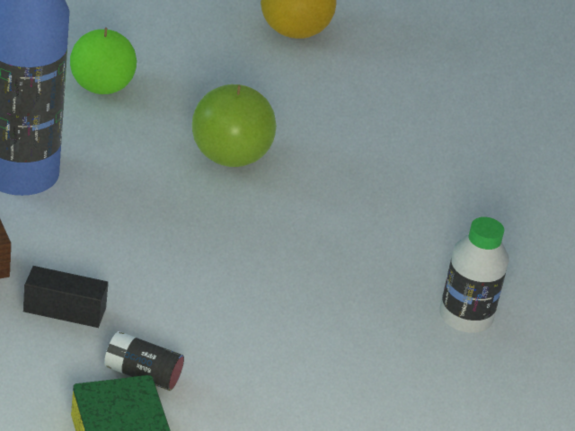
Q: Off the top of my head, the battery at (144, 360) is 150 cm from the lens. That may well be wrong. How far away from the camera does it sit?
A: 168 cm
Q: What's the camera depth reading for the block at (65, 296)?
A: 173 cm
